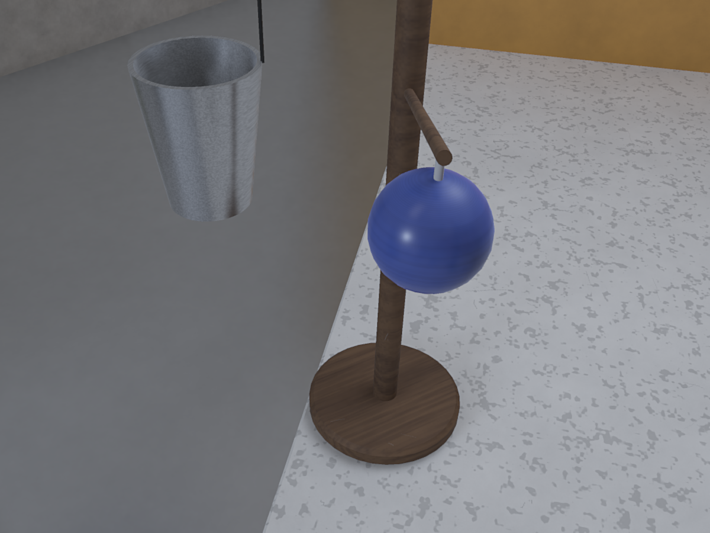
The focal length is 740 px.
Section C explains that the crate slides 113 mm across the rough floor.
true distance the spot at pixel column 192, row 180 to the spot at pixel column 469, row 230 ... 227 mm
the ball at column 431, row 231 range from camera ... 231 mm
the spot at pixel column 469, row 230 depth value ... 234 mm
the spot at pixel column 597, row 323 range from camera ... 588 mm
